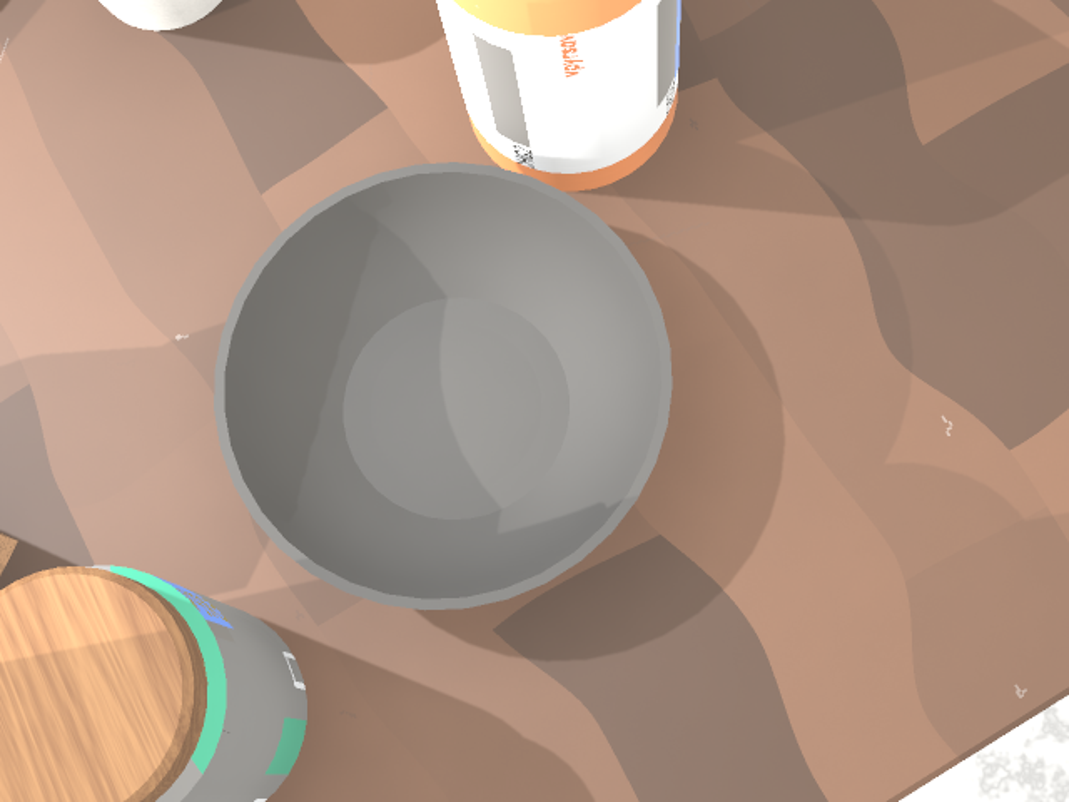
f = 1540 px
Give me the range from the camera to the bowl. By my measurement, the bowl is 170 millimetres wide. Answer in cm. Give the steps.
Physical span = 17.0 cm, as given
Endpoints: (214, 385), (672, 385)
Apparent span = 672 - 214 = 458 px
Distance from the camera = focal length · physical span / apparent span = 1540 · 17.0 / 458 = 57.2 cm
